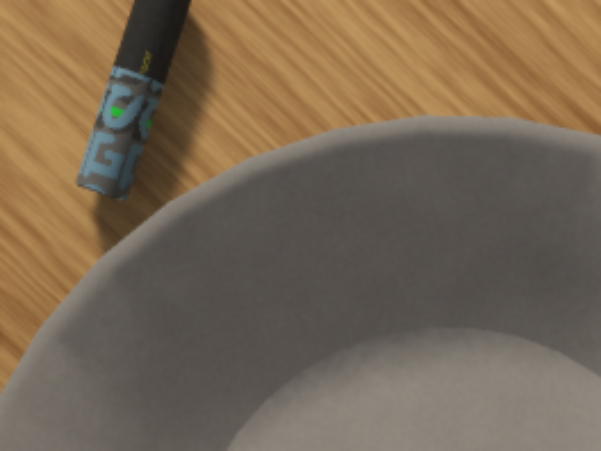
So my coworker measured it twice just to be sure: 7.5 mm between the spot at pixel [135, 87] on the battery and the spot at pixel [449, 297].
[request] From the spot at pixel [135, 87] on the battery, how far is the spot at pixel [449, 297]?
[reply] That 7.5 mm doesn't fit this picture. I'd estimate 7.5 centimetres.
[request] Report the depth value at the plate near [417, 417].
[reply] ~19.4 centimetres
